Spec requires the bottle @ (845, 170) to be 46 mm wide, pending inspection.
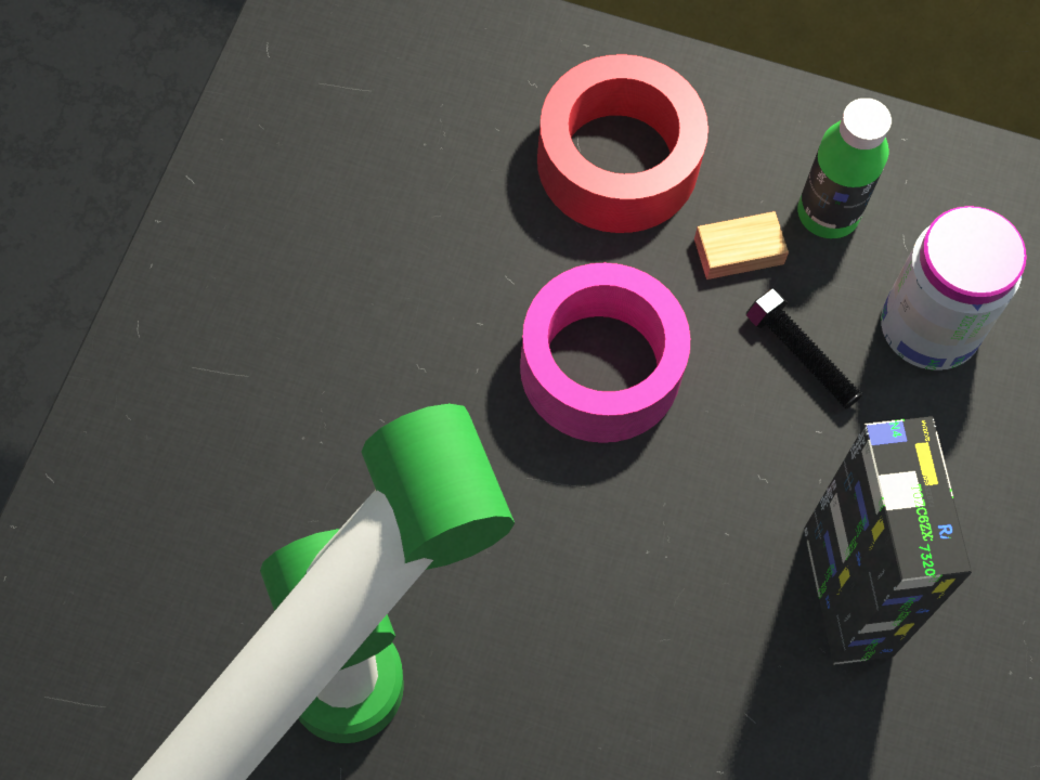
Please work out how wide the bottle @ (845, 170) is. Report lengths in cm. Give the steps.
Distance ≈ 114.5 cm
Opposite edges: (816, 155), (877, 181)
Apparent size = √((877 - 816)² + (181 - 155)²) = 66 px
Focal length ≈ 1760 px
True size = distance · apparent size / focal length = 114.5 · 66 / 1760 = 4.3 cm
